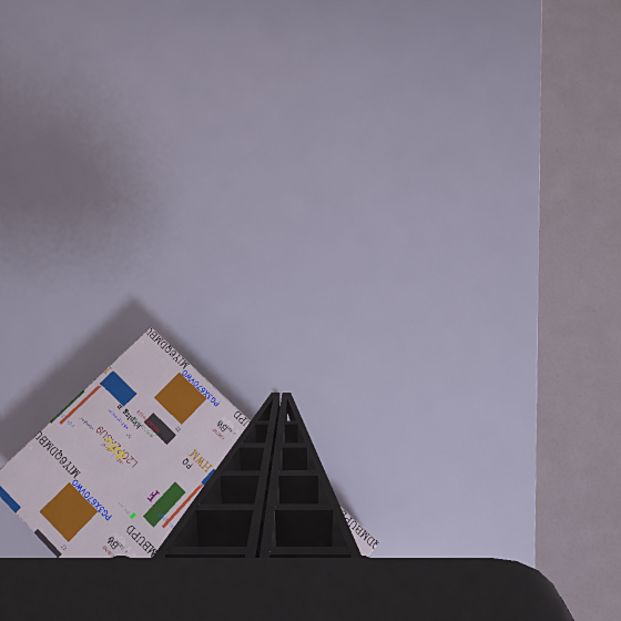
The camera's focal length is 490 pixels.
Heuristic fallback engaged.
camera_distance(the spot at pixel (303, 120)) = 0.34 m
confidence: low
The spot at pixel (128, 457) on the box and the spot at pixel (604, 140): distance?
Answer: 1.623 m.
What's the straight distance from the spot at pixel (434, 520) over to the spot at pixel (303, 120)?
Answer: 0.311 m.
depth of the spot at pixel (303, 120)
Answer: 0.39 m.
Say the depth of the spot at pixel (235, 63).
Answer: 0.399 m.
